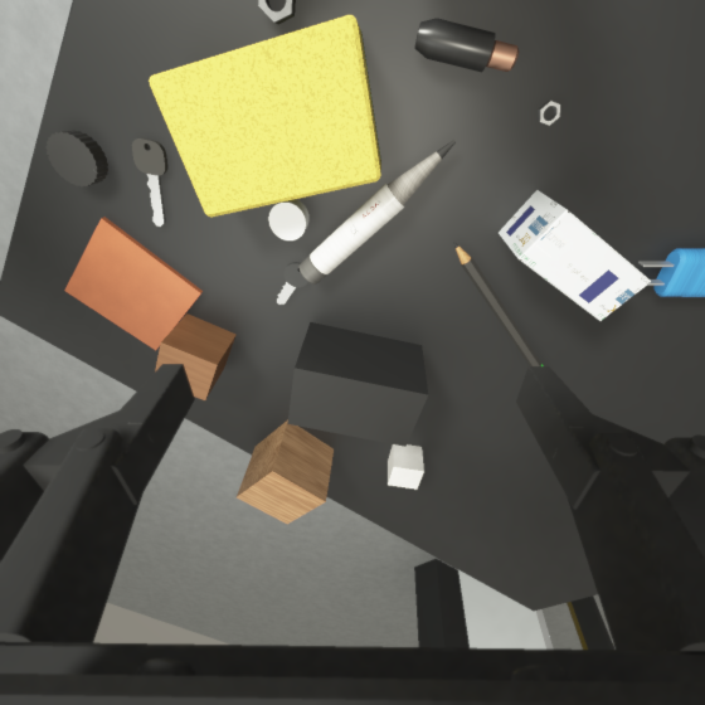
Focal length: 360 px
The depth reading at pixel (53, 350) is 160 cm.
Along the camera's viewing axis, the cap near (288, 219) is 23 cm out.
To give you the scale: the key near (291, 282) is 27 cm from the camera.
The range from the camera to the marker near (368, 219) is 22 cm.
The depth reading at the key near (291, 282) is 27 cm.
